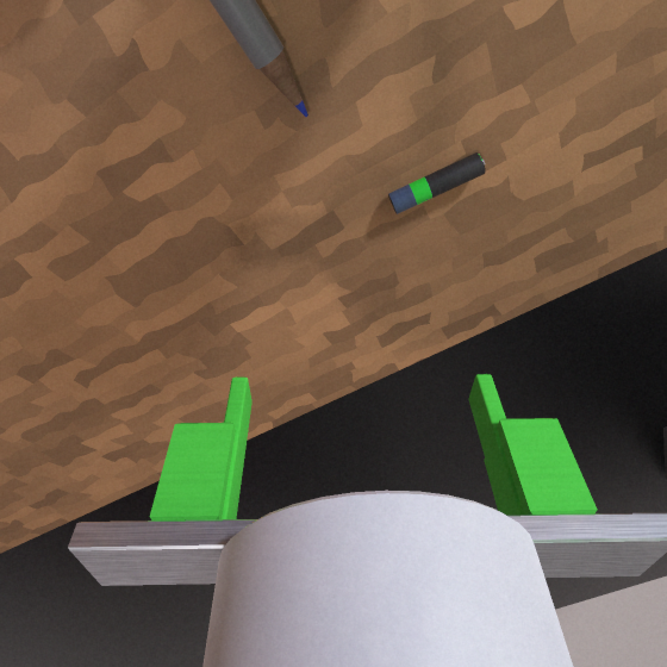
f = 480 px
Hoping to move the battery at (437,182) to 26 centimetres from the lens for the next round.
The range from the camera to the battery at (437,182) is 21.9 centimetres.
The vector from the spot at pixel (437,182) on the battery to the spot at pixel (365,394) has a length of 126.8 centimetres.
